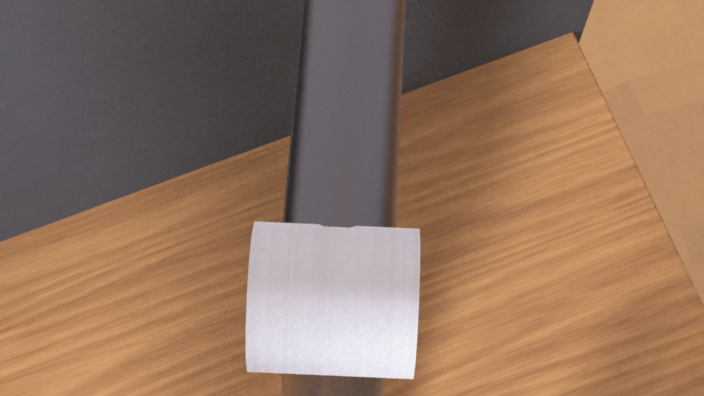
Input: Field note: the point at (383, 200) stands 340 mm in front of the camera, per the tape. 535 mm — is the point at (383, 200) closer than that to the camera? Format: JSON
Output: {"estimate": true}
